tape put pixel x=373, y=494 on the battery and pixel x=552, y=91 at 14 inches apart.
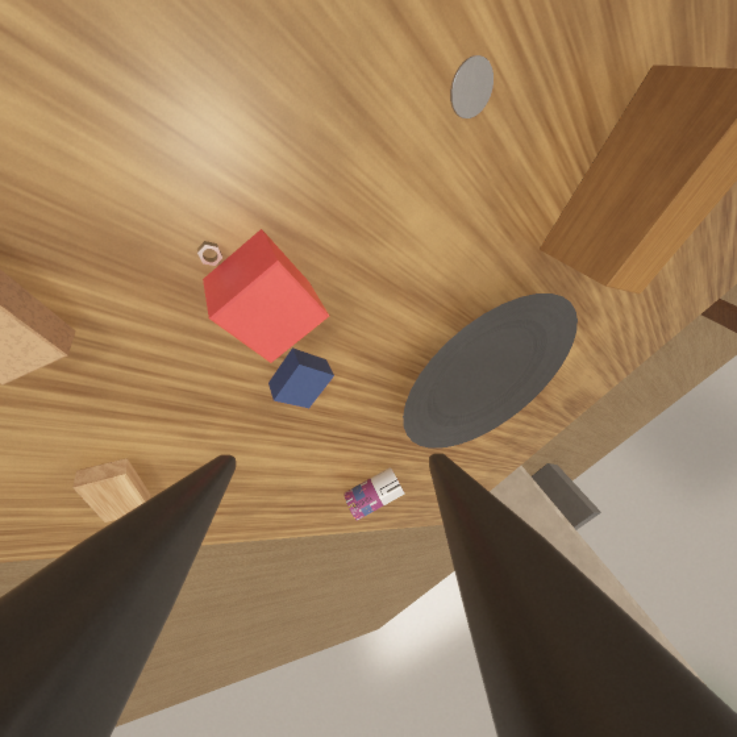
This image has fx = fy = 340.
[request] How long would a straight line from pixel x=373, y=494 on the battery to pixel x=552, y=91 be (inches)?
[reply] Using the given value, 14 inches.
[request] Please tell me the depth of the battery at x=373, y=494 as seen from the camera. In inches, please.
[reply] 14.6 inches from the camera.
